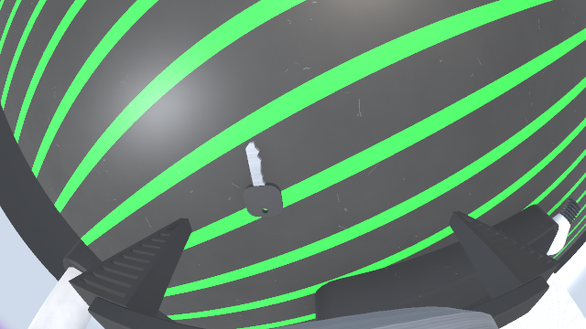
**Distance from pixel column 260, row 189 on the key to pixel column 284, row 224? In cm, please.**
3.4 cm

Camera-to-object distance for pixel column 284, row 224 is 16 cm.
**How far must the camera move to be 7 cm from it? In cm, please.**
9 cm

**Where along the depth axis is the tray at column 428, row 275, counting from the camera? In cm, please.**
15.7 cm

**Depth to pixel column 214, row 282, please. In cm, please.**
19.5 cm

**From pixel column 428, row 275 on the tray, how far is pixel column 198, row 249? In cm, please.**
19.4 cm

